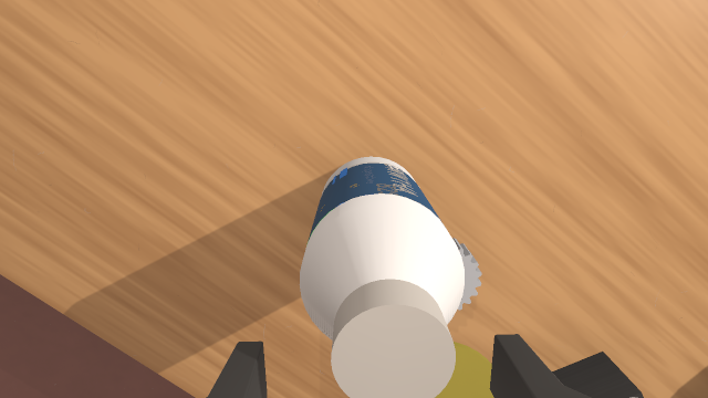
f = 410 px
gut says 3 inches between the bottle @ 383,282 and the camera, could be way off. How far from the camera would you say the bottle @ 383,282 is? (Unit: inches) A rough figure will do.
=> 4 inches
